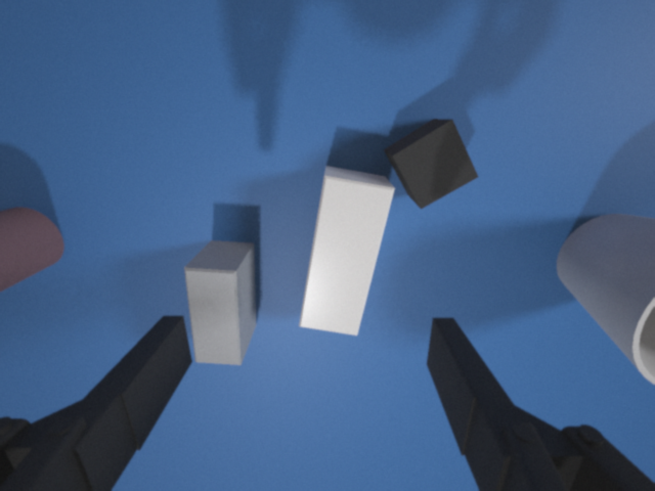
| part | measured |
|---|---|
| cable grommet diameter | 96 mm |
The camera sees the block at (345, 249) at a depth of 193 mm.
